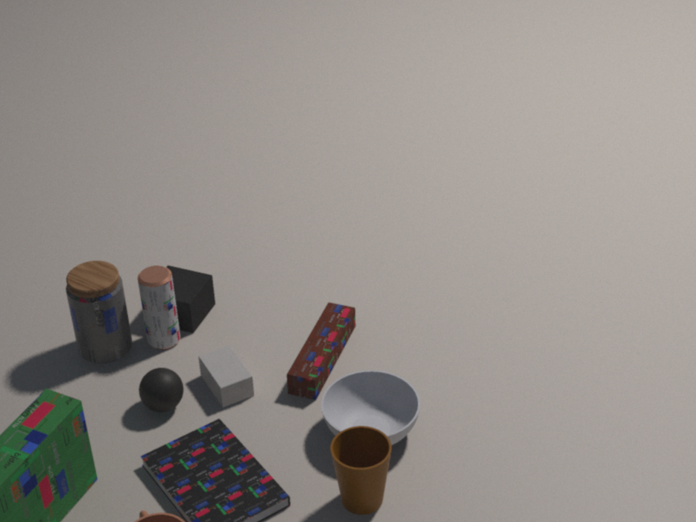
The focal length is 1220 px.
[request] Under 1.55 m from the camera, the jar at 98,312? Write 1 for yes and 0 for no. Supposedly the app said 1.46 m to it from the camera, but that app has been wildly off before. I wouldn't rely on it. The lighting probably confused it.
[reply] 0
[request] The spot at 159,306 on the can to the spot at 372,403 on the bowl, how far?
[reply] 0.37 m
